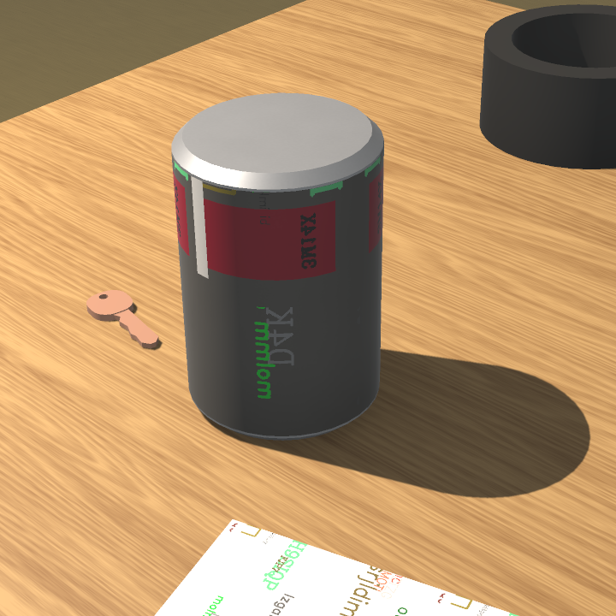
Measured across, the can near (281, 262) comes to 2.8 inches.
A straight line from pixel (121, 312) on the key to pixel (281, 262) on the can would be 5.4 inches long.
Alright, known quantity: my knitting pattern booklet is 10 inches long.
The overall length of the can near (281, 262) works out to 5 inches.
